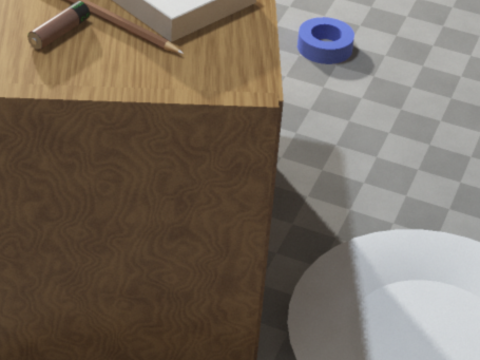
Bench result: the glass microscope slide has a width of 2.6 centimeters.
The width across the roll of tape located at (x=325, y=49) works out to 5.6 centimeters.
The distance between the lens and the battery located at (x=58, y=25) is 92.8 centimeters.
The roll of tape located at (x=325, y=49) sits 135.5 centimeters from the camera.
